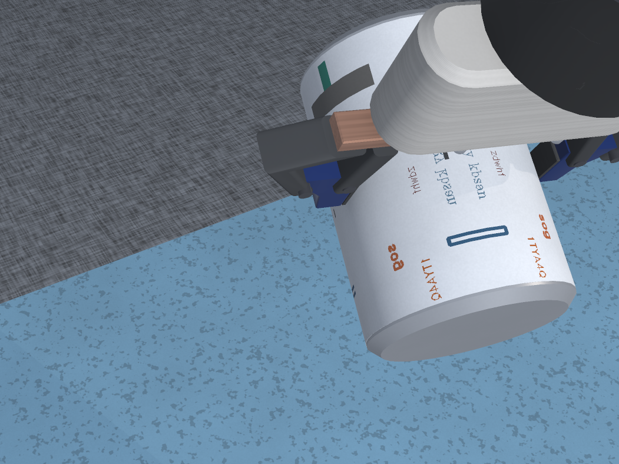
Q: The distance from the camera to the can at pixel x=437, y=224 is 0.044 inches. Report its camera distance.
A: I think there's been a mix-up: it looks like 12.3 inches, not 0.044 inches.
